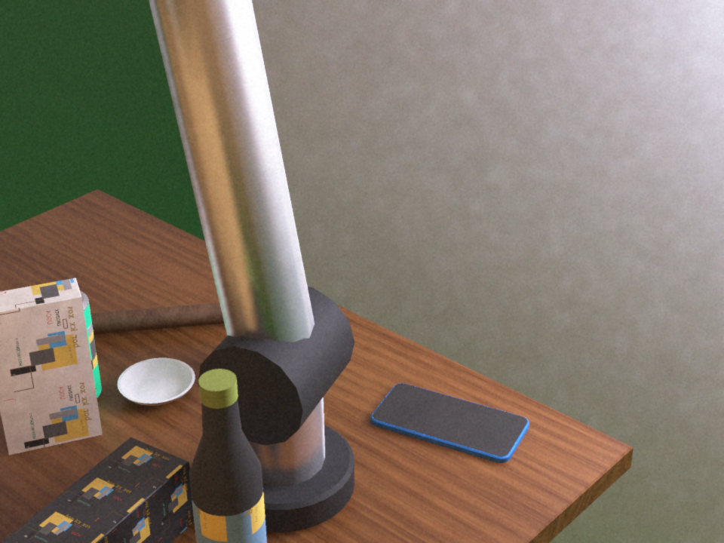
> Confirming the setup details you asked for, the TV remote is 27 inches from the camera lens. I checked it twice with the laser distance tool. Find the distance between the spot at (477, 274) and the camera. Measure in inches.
69.6 inches.
